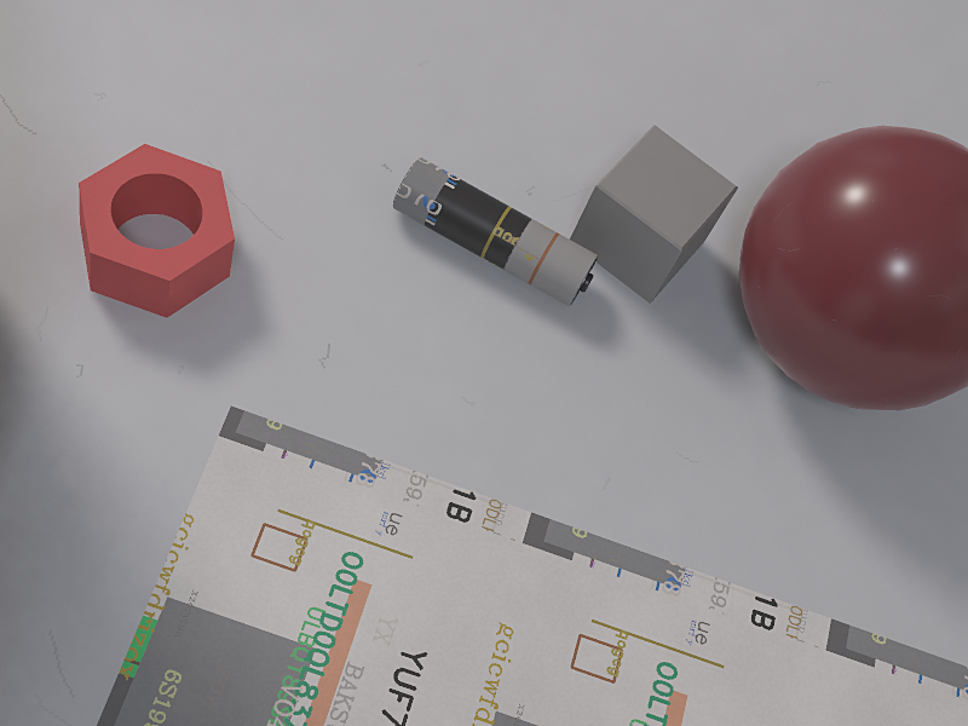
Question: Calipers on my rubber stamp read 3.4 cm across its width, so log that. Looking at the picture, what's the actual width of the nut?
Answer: 3.3 cm.

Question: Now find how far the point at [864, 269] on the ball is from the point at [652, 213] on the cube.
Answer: 5.6 cm.

